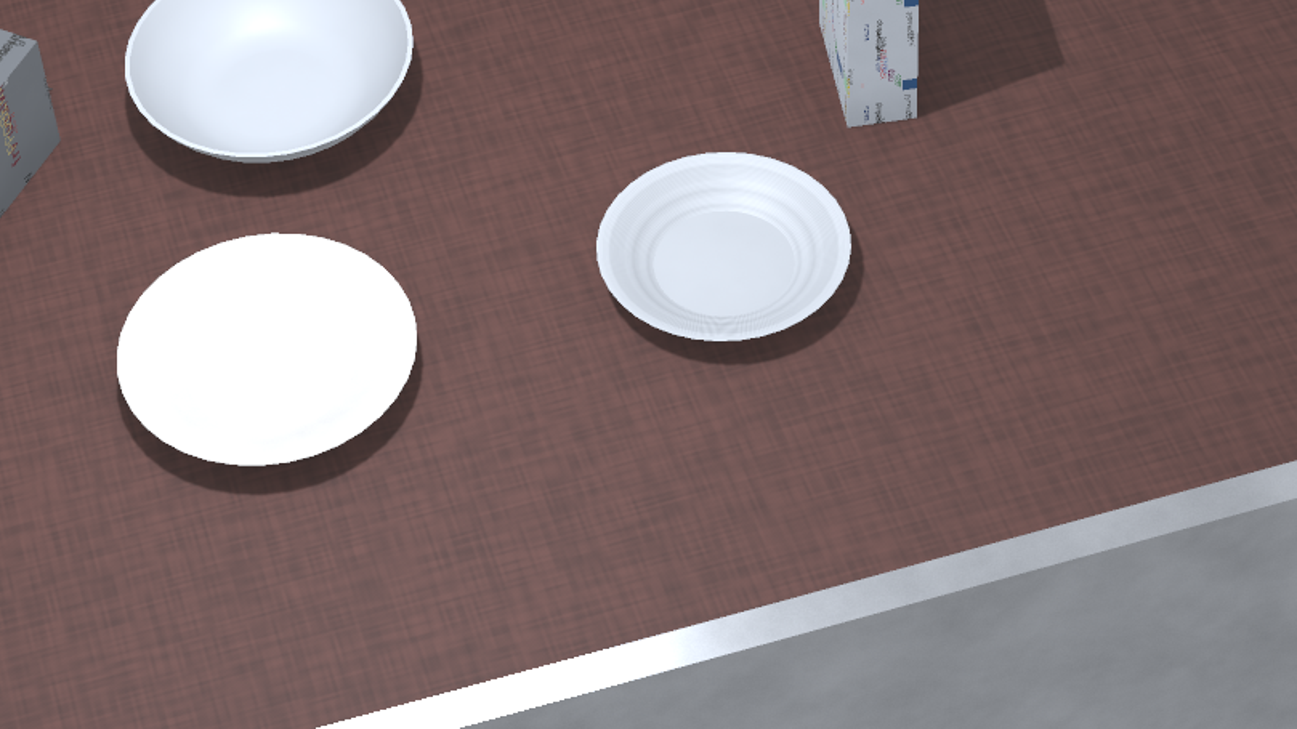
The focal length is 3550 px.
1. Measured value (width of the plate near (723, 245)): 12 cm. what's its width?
From what you told me, 12 cm.
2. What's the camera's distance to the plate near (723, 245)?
The depth is 171 cm.
